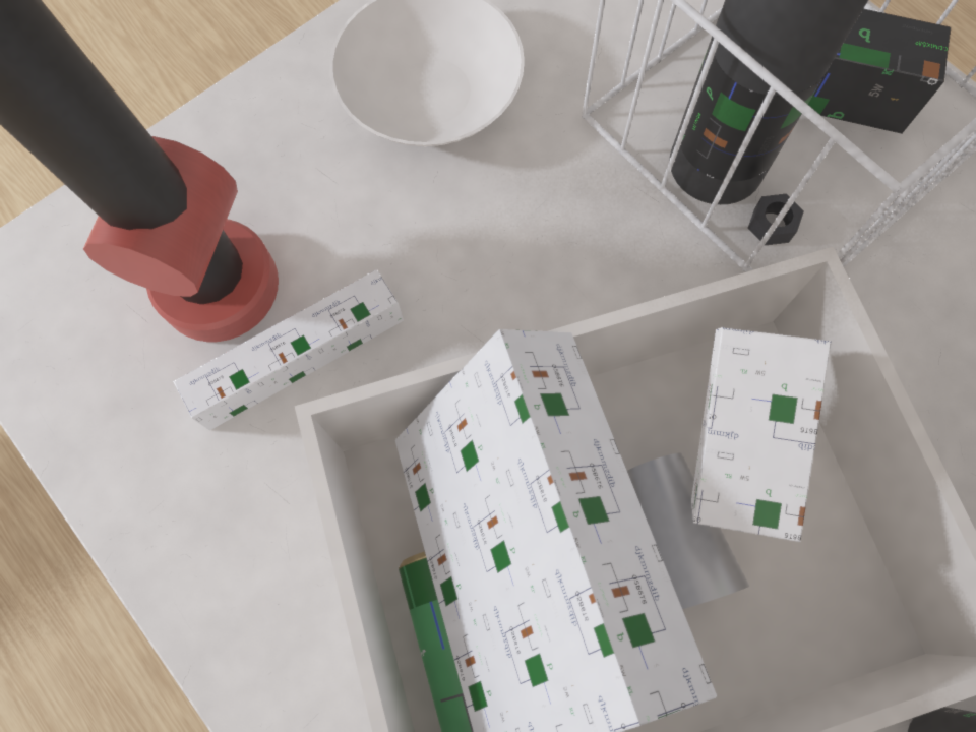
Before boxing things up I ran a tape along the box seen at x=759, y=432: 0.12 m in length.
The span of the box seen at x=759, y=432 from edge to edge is 0.07 m.
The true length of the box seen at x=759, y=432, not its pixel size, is 0.12 m.
